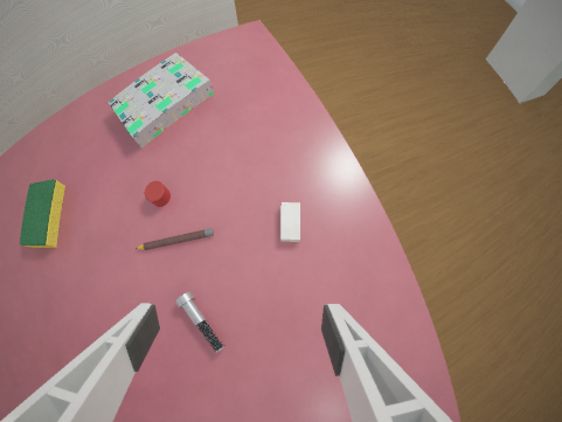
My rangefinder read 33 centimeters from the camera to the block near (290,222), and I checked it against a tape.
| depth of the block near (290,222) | 33 centimeters. |
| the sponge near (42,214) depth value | 31.3 centimeters. |
